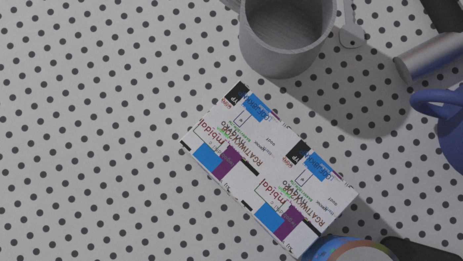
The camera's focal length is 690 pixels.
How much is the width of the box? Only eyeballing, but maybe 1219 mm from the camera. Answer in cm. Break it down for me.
Depth ≈ 49.0 cm
Edge pixels: (236, 202), (299, 136)
Span in the image = √((299 − 236)² + (202 − 136)²) = 91 px
True span = depth × span in the image ÷ focal length = 49.0 × 91 ÷ 690 = 6.5 cm
